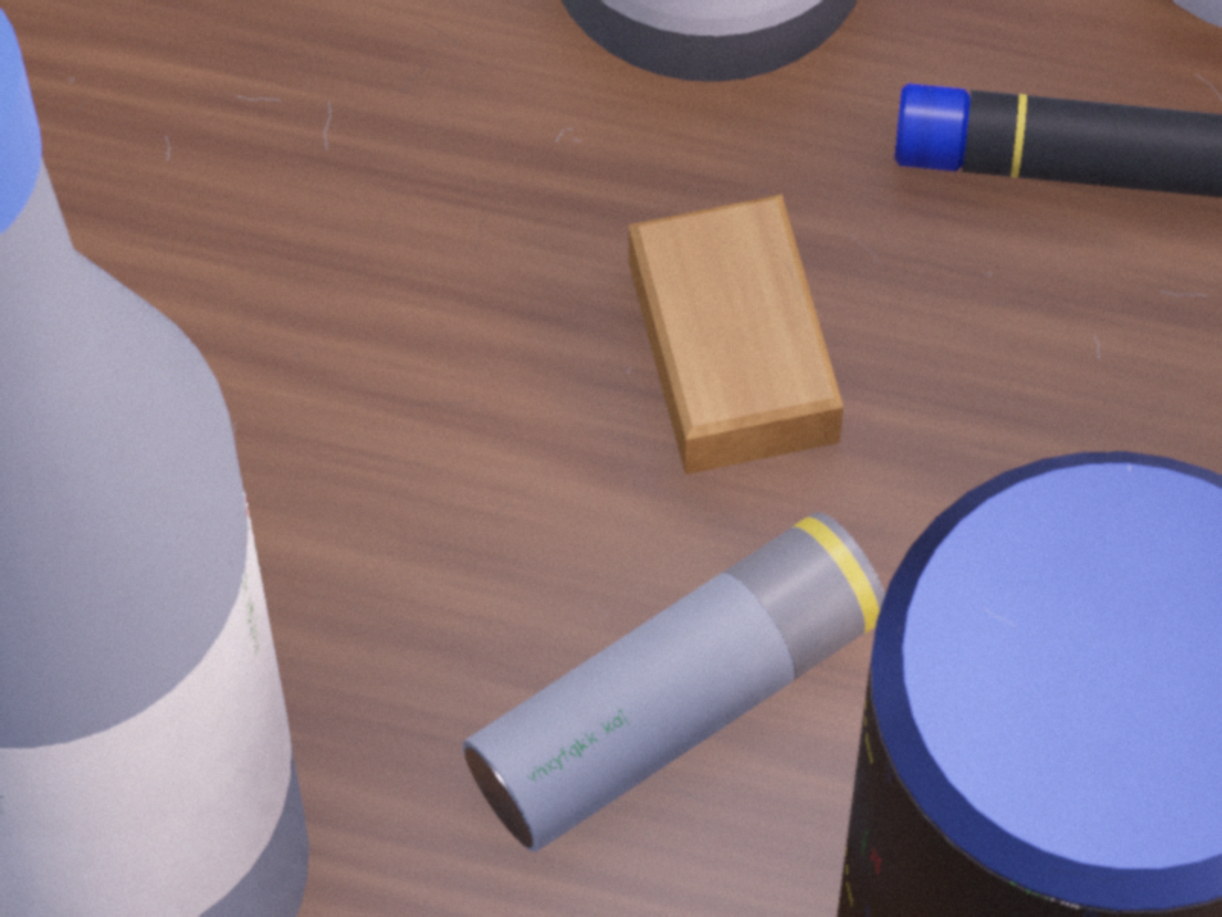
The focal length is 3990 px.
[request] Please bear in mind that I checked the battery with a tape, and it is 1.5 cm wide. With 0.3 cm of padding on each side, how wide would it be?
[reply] 2.1 cm
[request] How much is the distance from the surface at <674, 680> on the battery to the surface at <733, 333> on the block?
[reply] 4.8 cm
